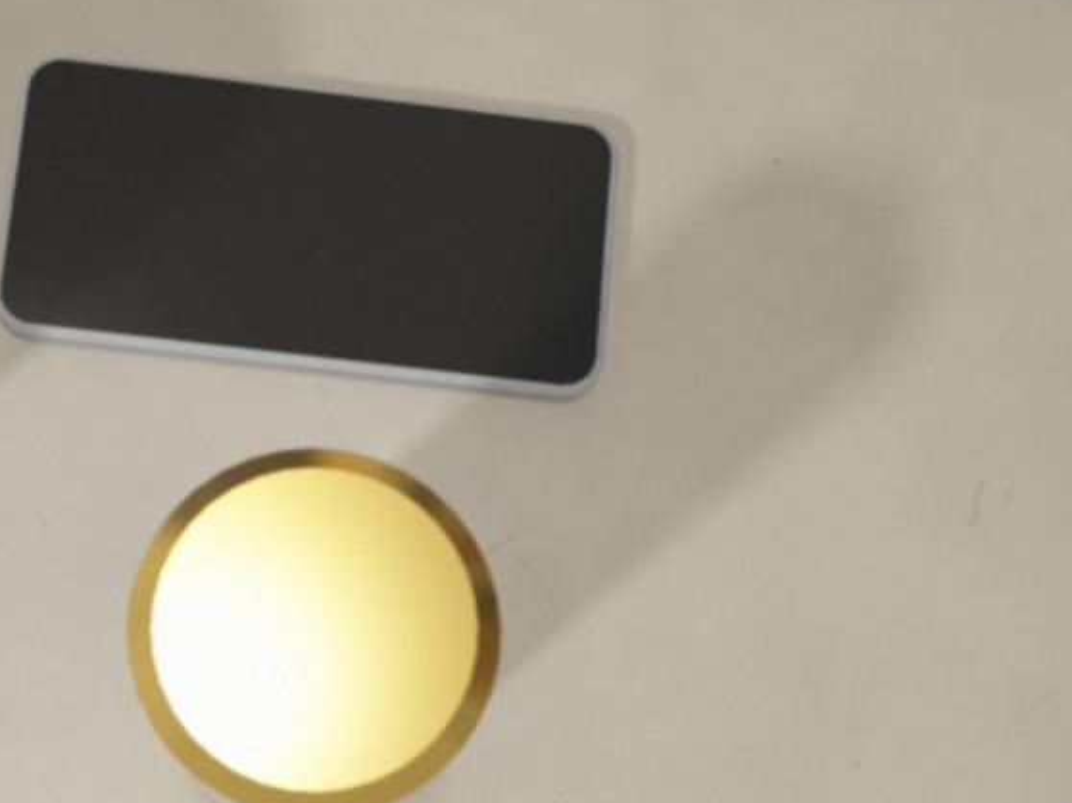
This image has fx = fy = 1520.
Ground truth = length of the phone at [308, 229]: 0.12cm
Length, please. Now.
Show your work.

0.12cm can't be right, so I'll go by the picture.
Distance from the camera: about 35.1 cm
Edge pixels: (6, 192), (610, 268)
Size in the image = sqrt((610 - 6)^2 + (268 - 192)^2) = 609 px
Real size = distance from the camera * size in the image / focal length = 35.1 * 609 / 1520 = 14.1 cm
